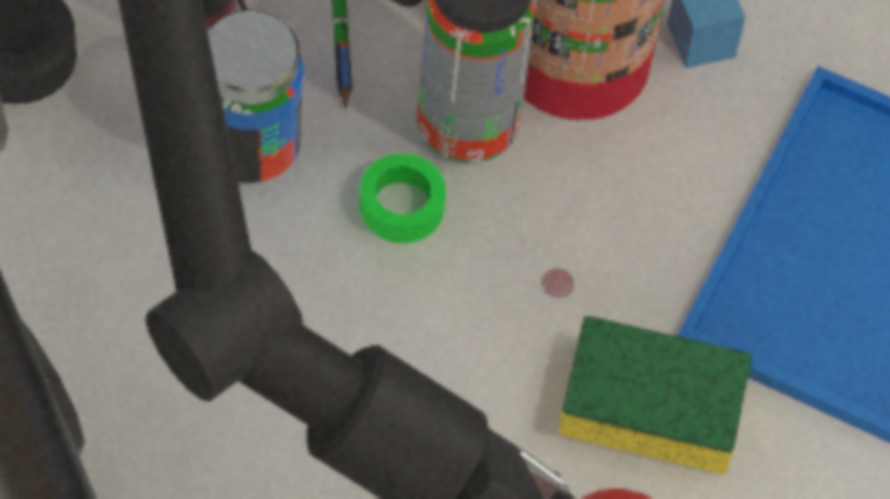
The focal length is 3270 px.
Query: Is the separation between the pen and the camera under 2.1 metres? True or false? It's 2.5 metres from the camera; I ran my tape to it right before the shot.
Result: false
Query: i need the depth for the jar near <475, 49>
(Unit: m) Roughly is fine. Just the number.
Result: 2.3
